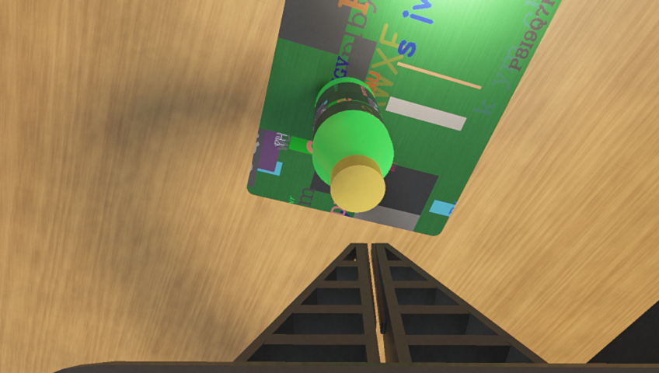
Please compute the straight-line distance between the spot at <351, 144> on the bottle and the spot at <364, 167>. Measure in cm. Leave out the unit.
2.4
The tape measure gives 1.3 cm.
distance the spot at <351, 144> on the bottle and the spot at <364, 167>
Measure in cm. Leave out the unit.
1.3
